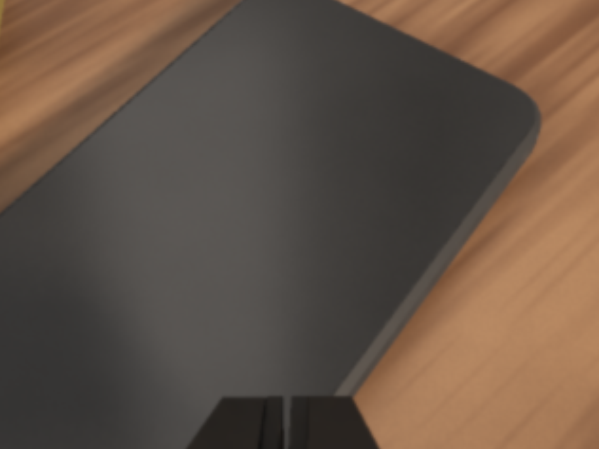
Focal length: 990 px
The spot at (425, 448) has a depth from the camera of 17.4 cm.
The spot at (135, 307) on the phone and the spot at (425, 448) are 5.6 cm apart.
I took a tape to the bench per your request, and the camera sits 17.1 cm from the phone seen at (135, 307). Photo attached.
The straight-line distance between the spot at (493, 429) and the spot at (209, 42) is 9.8 cm.
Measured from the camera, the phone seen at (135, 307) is 17.1 cm away.
